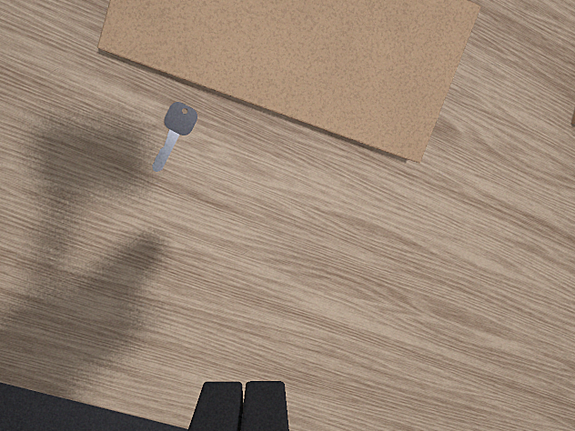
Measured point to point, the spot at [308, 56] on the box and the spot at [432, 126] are 103 millimeters apart.
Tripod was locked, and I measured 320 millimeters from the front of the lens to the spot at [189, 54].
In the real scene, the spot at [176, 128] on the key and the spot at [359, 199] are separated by 146 millimeters, point to point.
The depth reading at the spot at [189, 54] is 320 millimeters.
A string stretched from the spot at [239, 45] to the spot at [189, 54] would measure 32 millimeters.
